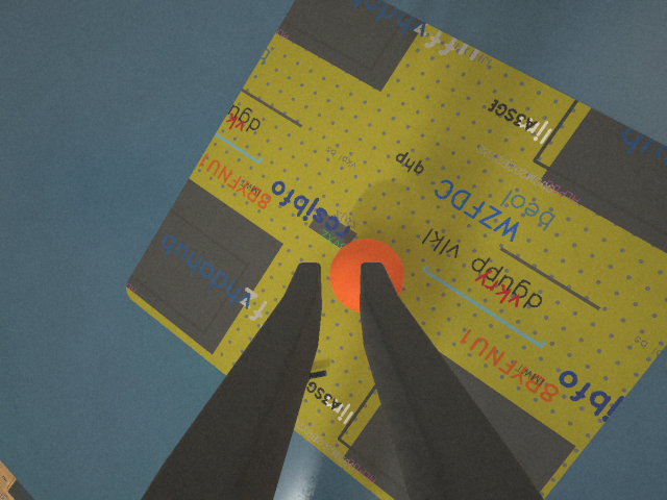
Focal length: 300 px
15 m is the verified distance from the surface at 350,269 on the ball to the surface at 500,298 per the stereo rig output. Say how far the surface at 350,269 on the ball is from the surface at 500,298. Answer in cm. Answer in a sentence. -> That 15 m doesn't fit this picture. I'd estimate 15.3 centimetres.
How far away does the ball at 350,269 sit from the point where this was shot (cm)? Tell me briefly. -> 23.9 centimetres.
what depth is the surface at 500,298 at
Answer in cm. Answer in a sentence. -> It's 27.9 centimetres away.
